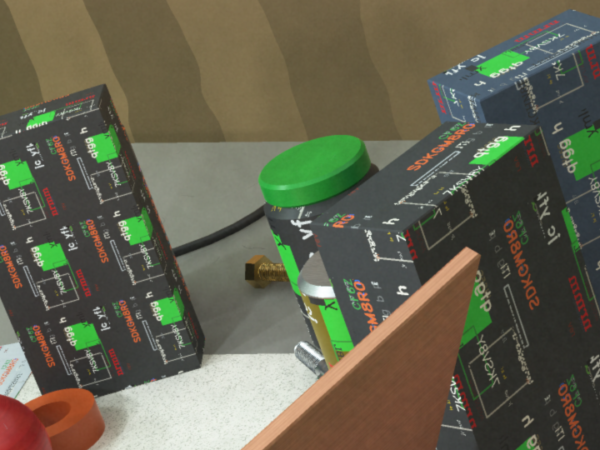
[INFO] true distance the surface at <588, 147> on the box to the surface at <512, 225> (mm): 170
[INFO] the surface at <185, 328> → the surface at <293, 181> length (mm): 139
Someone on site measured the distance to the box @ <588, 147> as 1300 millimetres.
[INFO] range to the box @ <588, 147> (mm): 1300
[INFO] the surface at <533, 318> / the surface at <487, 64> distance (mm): 193
